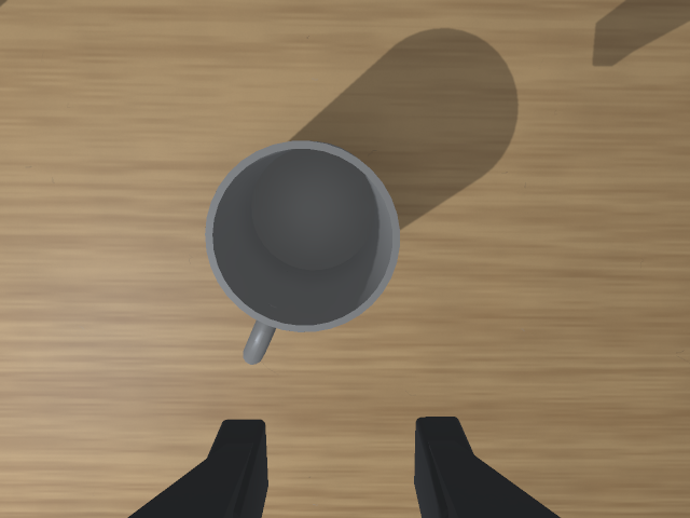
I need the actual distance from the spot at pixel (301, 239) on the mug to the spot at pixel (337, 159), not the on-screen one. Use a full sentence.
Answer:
The 3D distance between the spot at pixel (301, 239) on the mug and the spot at pixel (337, 159) comes to 52 millimetres.
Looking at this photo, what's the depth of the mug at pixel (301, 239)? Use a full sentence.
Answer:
Along the camera's viewing axis, the mug at pixel (301, 239) is 296 millimetres out.
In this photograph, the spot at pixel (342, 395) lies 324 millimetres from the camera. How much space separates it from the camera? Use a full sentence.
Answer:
Seen from the camera, the spot at pixel (342, 395) lies at a depth of 324 millimetres.
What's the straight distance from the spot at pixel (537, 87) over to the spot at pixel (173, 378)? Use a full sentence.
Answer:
Taking depth into account, the spot at pixel (537, 87) and the spot at pixel (173, 378) are 282 millimetres apart.
